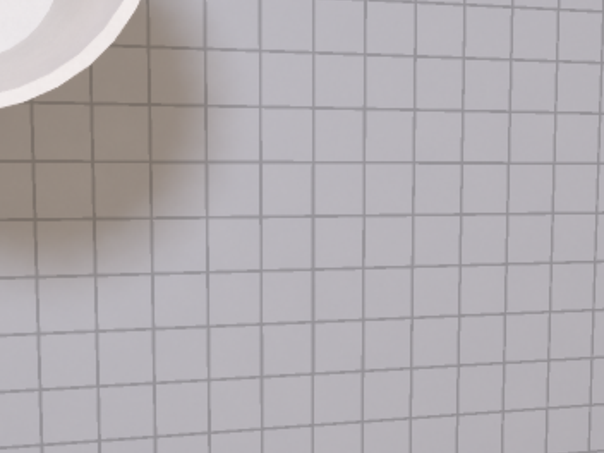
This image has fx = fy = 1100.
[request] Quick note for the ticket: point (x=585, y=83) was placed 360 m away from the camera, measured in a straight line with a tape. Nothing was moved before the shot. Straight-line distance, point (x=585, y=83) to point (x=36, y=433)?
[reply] 203 mm
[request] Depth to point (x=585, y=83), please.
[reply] 360 m can't be right. It looks like about 356 mm.
